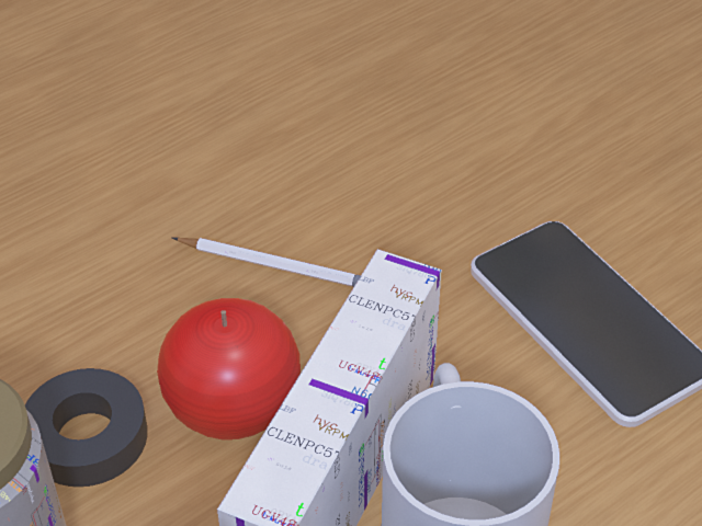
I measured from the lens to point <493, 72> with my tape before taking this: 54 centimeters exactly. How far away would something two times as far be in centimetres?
108
